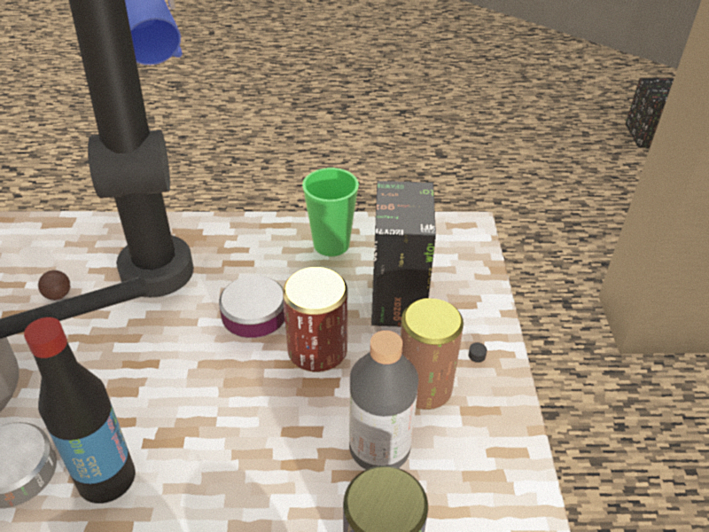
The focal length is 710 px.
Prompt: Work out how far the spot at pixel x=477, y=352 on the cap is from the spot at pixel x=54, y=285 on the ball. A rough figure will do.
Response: 54 cm.

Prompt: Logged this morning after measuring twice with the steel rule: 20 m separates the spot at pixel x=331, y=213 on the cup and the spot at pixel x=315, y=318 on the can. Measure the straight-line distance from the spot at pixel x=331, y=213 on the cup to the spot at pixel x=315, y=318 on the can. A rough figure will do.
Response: About 20 cm, going by the photo. Is 20 m a typo?

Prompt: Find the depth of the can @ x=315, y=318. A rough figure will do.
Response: 78 cm.

